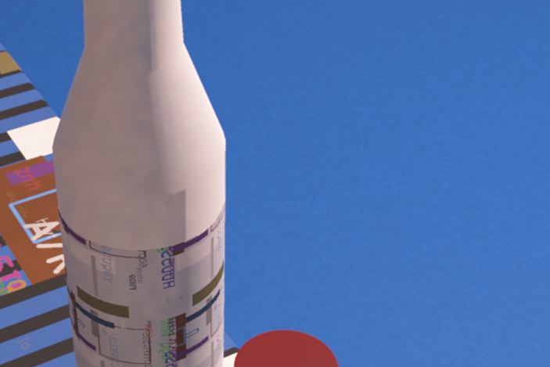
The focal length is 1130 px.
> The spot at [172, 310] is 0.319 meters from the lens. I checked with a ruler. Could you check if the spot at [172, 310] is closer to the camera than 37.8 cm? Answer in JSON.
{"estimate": true}
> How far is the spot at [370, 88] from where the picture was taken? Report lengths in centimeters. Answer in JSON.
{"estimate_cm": 160.1}
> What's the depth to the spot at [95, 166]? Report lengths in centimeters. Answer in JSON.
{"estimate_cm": 29}
